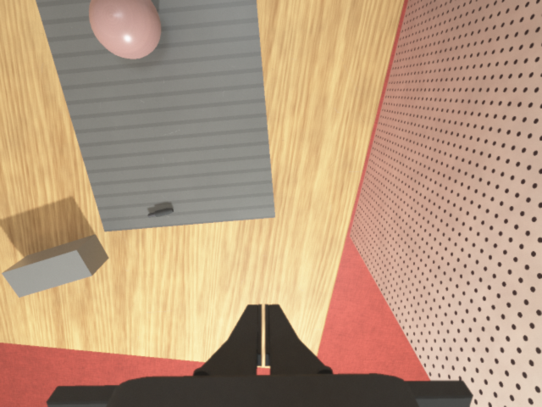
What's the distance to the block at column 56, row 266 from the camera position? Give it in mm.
399 millimeters.

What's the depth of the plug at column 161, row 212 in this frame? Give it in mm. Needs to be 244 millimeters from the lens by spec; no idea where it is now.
415 millimeters.

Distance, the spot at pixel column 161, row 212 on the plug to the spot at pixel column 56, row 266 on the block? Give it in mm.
148 millimeters.

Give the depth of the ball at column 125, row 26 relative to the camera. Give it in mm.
291 millimeters.

